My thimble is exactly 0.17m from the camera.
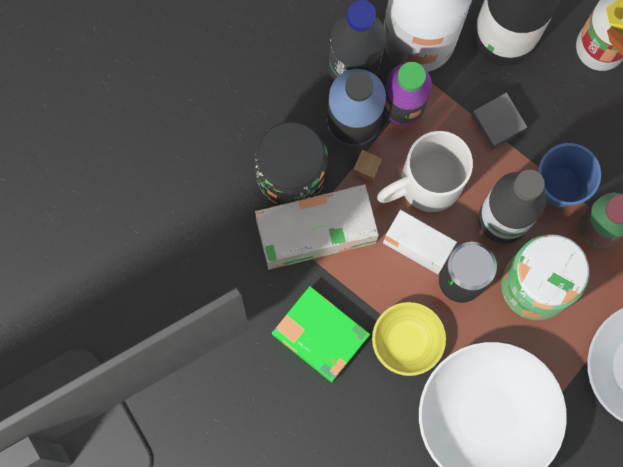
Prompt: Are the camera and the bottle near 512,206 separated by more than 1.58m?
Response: yep

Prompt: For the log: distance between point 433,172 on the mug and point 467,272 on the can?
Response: It comes to 0.19m.

